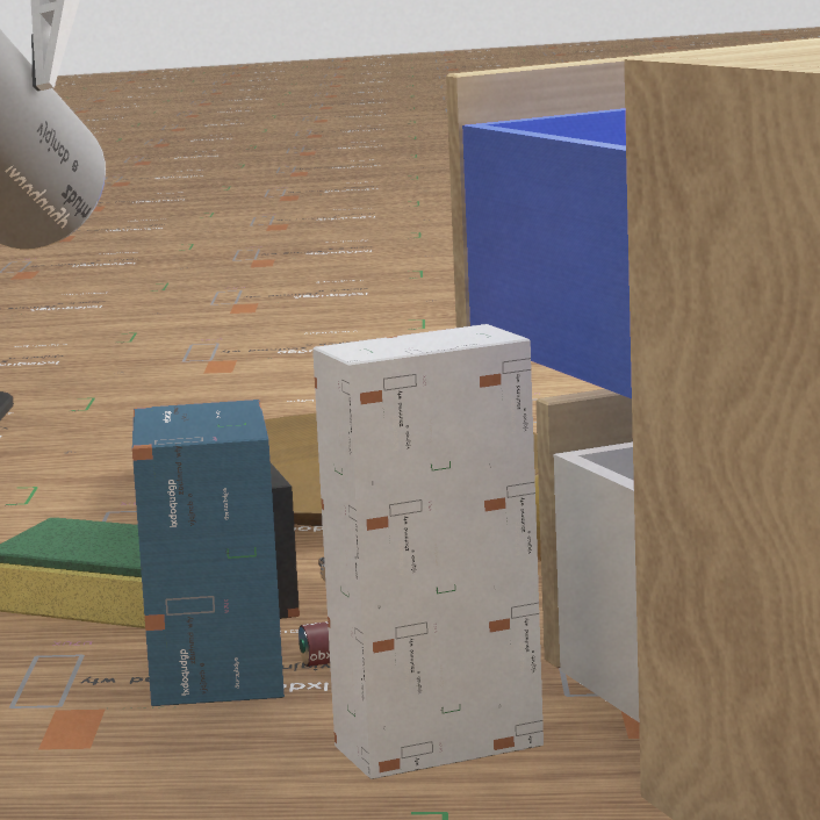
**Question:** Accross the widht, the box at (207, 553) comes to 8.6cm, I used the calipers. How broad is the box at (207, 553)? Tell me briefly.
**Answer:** 8.6cm

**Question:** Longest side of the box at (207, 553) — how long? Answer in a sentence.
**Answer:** It's 19.8cm long.

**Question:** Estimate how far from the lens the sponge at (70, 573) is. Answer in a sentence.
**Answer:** The depth is 151.7cm.

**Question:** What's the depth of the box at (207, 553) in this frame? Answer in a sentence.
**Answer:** That's 132.2cm.

